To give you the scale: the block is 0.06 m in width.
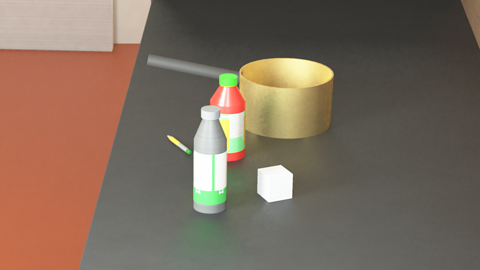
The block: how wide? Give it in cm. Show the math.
True size ≈ 6.0 cm (given)
No estimate is needed, so the answer is 6.0 cm.
